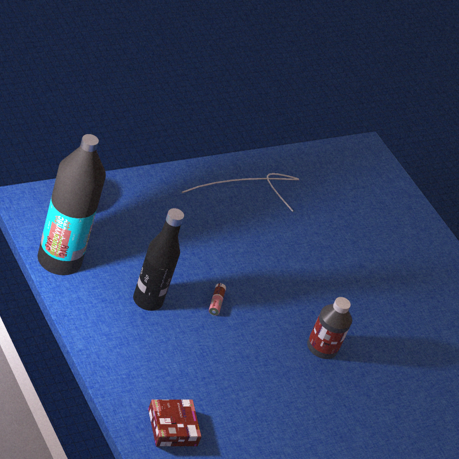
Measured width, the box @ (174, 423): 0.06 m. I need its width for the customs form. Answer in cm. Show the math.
Real span ~ 6.0 cm (your figure)
Answer: 6.0 cm
